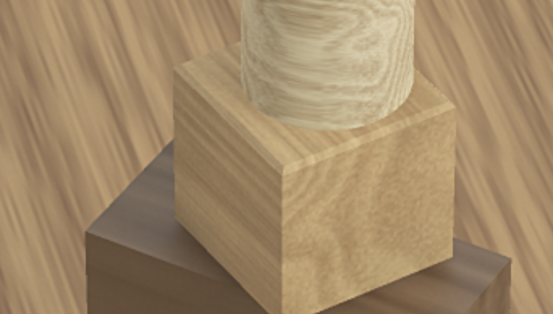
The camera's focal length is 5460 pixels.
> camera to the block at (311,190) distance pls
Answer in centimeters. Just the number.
88.6
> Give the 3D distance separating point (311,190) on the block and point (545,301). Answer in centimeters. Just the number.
23.5
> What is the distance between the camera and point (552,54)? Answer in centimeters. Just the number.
118
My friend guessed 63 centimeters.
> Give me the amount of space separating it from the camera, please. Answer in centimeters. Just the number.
118
